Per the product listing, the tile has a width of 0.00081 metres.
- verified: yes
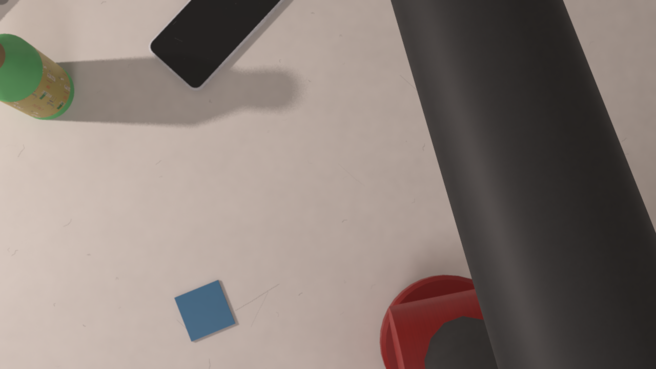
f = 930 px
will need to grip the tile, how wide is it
It looks closer to 0.046 metres, so I'd double-check that 0.00081 metres.
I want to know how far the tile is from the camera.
It's 0.906 metres away.
